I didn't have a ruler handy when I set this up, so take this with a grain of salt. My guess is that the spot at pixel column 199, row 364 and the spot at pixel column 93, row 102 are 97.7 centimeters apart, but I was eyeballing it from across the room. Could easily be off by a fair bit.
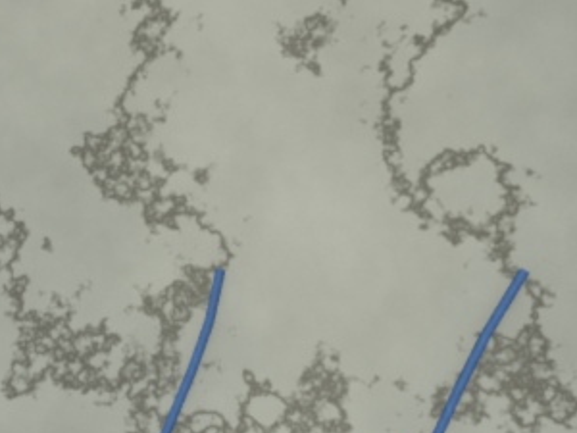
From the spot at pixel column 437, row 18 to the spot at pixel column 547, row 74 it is 5.5 centimeters.
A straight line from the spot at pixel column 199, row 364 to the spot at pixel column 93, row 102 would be 13.9 centimeters long.
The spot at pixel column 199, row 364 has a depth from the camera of 36.5 centimeters.
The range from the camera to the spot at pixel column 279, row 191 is 37.8 centimeters.
